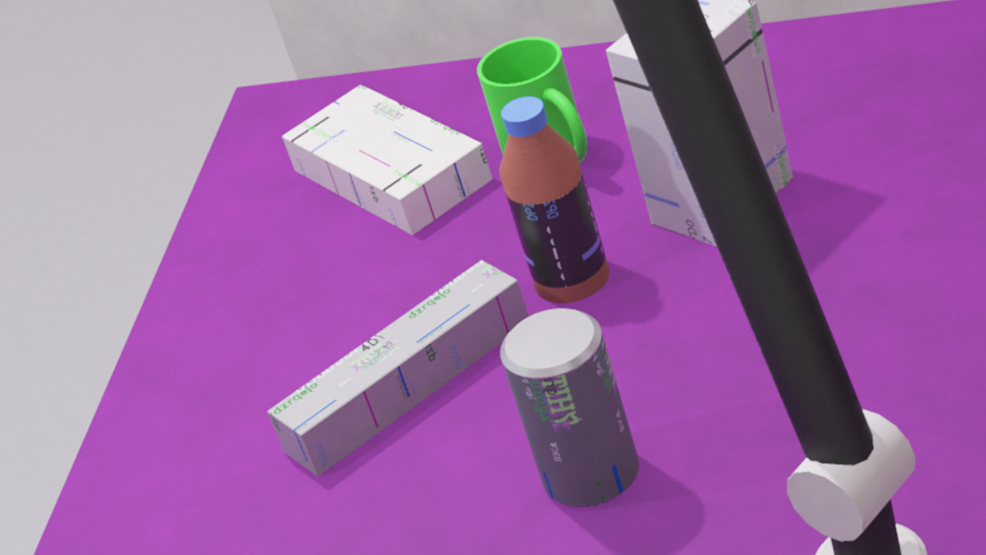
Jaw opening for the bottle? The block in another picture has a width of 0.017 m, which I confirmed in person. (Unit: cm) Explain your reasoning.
Depth: about 161.8 cm
Opposite edges: (510, 211), (586, 188)
Size in the image = sqrt((586 - 510)^2 + (211 - 188)^2) = 79 px
Focal length: about 2270 px
Real size = depth * size in the image / focal length = 161.8 * 79 / 2270 = 5.6 cm
